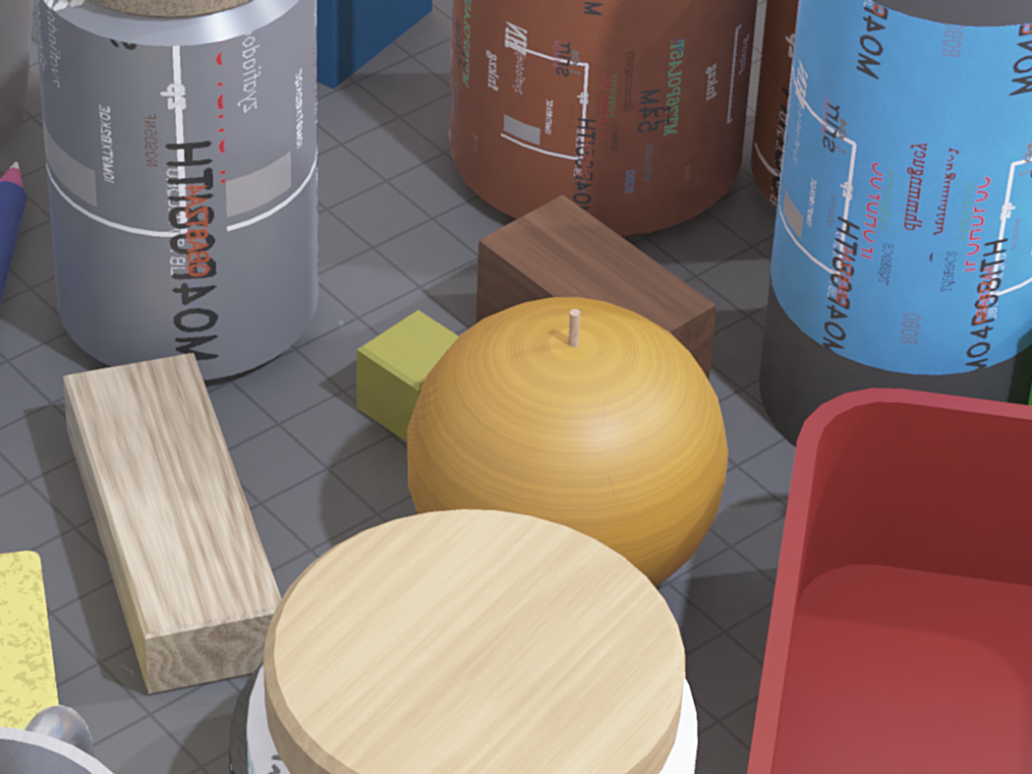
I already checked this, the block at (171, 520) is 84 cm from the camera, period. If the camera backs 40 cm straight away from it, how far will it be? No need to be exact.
124 cm
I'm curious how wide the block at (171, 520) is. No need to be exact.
Around 4 cm
